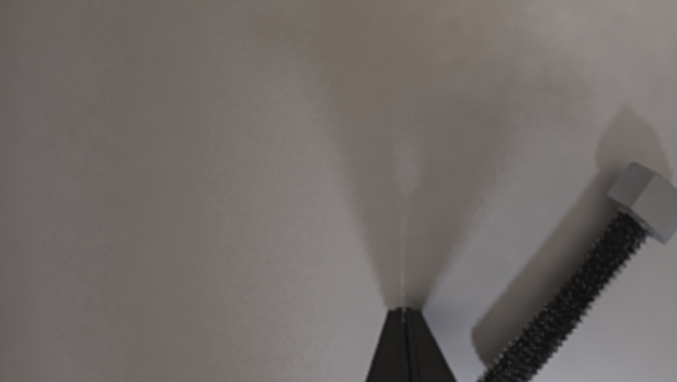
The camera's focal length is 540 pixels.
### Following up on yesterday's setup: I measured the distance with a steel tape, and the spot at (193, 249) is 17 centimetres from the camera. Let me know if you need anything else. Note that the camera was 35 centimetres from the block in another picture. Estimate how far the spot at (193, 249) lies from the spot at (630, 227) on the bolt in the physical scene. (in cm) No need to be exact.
13 centimetres

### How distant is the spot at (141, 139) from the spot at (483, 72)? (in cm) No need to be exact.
11 centimetres

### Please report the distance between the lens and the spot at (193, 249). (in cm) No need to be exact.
17 centimetres

